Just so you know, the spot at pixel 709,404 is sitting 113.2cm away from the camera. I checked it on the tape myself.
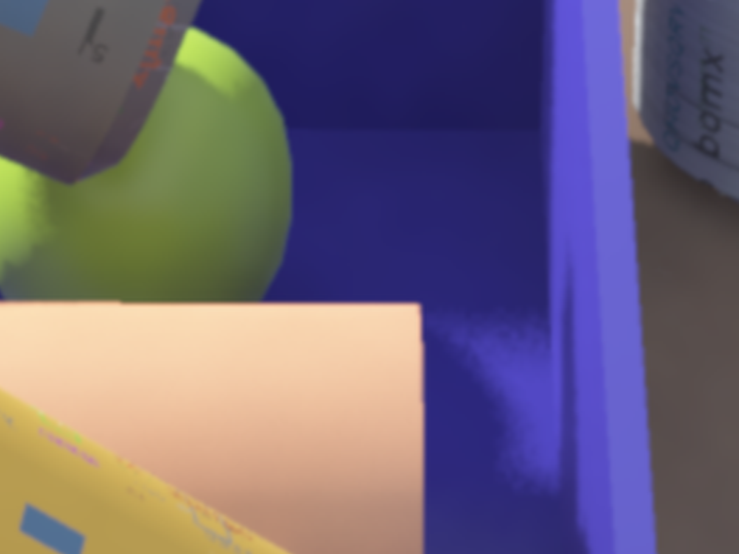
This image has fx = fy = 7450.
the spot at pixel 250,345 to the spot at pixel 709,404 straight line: 13.7cm
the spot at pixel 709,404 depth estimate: 113.2cm
